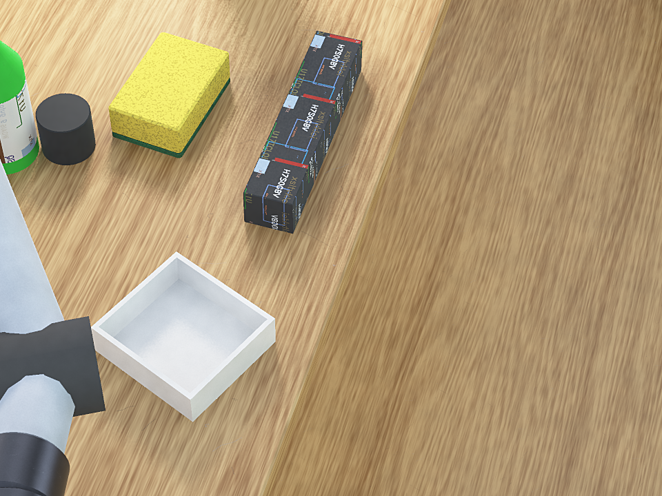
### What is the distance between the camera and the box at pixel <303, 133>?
Depth: 1.37 metres.

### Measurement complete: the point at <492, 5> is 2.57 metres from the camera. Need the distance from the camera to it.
That's 2.57 metres.

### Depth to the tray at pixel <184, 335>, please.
1.28 metres.

